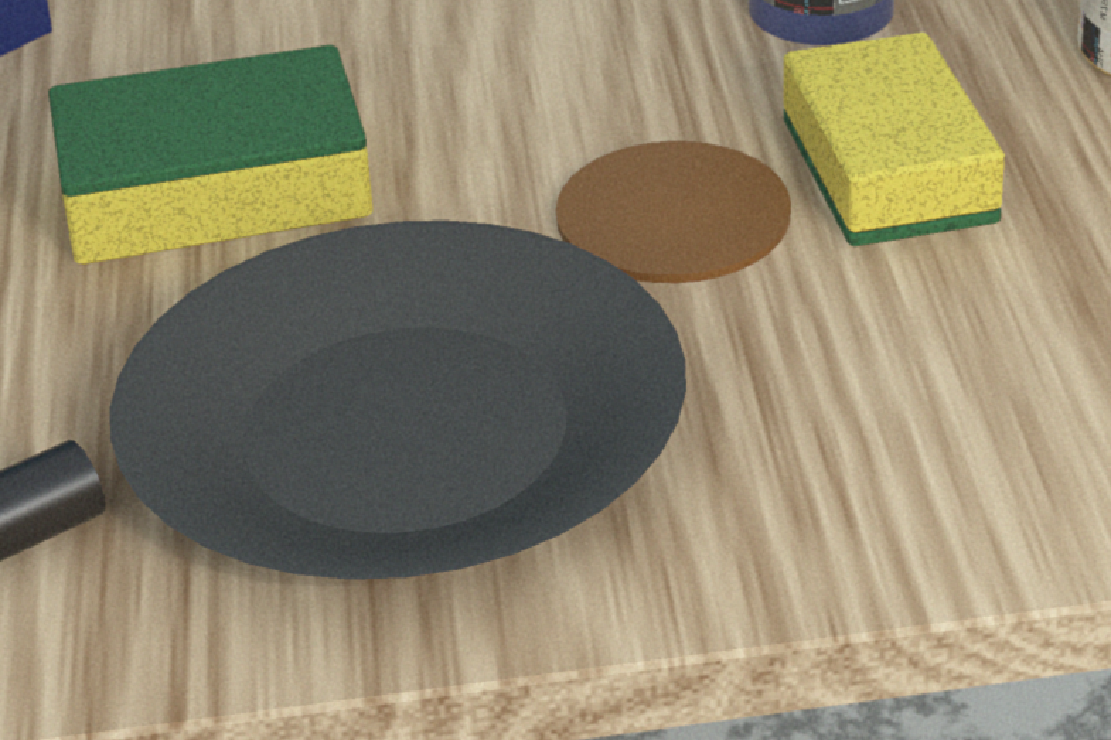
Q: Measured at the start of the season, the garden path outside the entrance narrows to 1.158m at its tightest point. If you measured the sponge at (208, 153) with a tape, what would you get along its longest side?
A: about 0.112m
